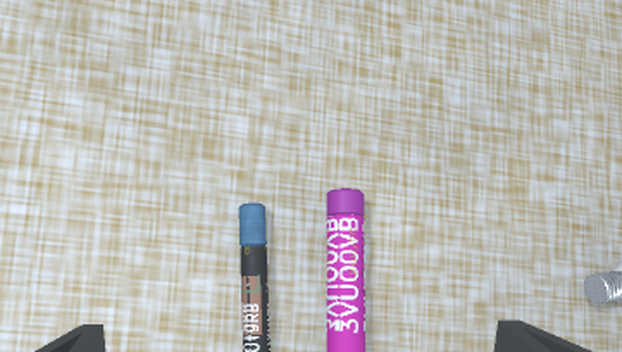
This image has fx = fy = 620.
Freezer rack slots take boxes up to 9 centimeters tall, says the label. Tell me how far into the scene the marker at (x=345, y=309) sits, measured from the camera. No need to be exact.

Somewhere near 21 centimeters.

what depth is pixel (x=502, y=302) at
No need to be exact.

Depth: 25 centimeters.

